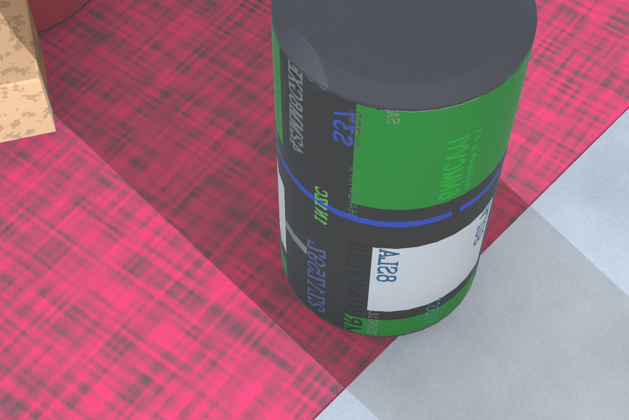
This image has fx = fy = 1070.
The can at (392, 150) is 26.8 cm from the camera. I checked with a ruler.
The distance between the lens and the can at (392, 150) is 26.8 cm.
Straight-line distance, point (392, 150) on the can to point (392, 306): 8 cm.
